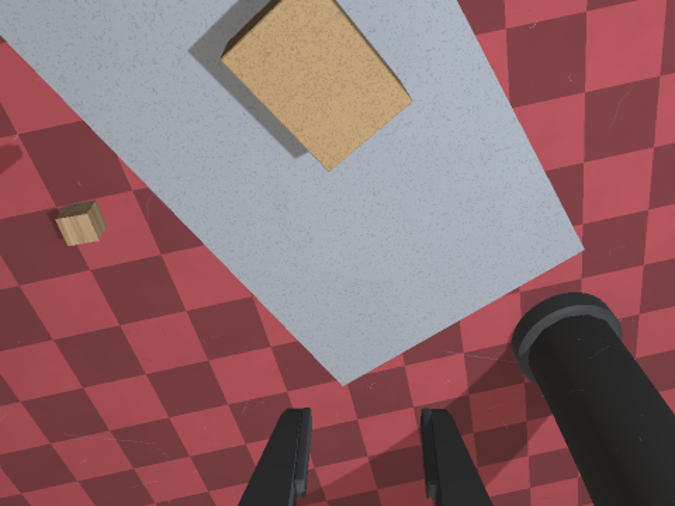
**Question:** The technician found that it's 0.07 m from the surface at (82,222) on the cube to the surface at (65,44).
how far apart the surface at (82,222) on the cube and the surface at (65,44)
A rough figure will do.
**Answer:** 0.07 m

